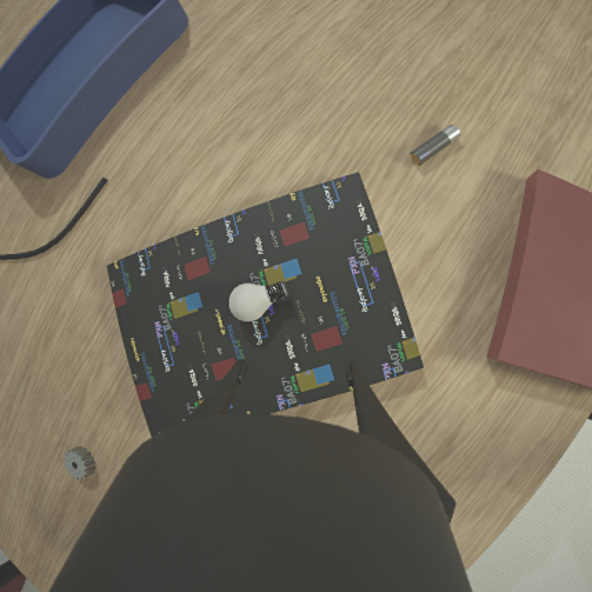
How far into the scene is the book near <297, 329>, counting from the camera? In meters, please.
about 0.298 m
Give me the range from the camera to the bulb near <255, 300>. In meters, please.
about 0.278 m
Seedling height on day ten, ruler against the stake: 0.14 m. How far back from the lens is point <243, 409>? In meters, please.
about 0.3 m
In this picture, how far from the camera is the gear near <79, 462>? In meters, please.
about 0.327 m
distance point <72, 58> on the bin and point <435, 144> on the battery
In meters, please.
about 0.473 m
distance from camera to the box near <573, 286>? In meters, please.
about 0.256 m
